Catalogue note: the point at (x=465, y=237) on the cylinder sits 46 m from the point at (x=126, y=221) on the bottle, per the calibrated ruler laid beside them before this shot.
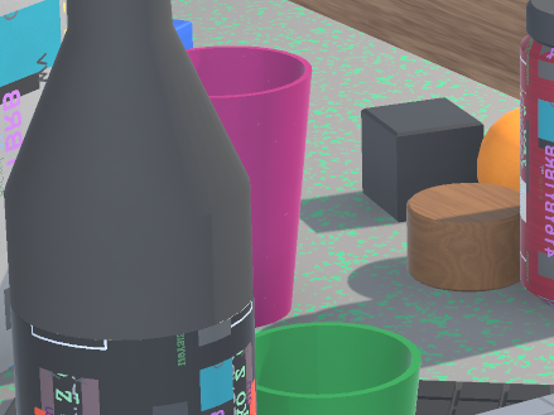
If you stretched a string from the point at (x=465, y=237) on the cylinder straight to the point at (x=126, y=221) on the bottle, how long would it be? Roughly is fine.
That 46 m doesn't fit this picture. I'd estimate 46 cm.
